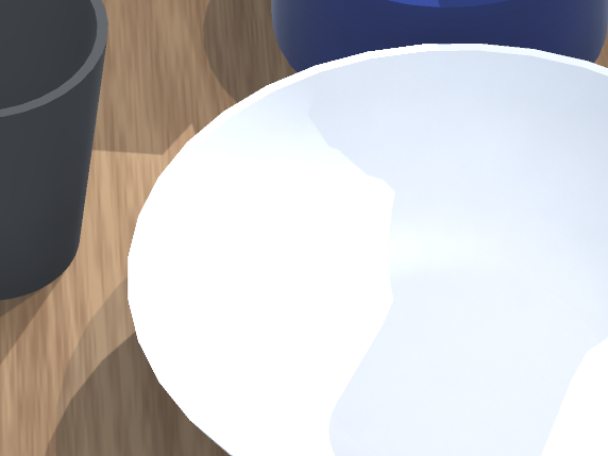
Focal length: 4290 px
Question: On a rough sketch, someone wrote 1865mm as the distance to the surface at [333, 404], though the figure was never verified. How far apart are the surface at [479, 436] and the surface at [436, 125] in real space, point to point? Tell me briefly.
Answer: approx 104mm

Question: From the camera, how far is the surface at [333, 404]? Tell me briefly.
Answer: Roughly 1185mm.

